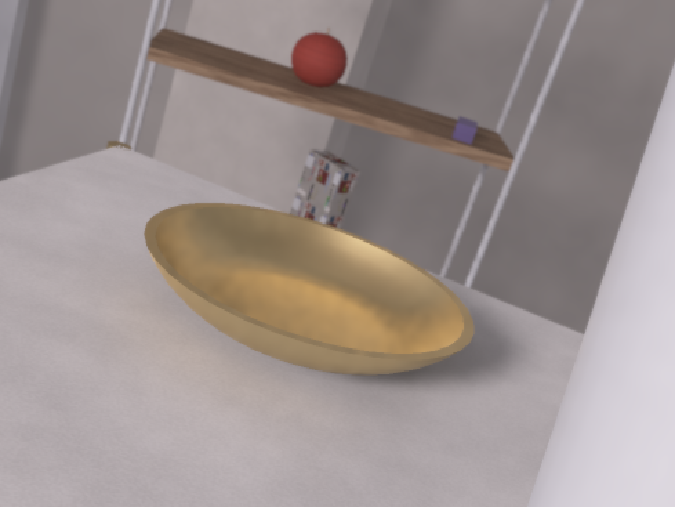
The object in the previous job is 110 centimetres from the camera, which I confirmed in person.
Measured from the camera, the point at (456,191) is 386.7 centimetres away.
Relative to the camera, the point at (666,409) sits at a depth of 14.2 centimetres.
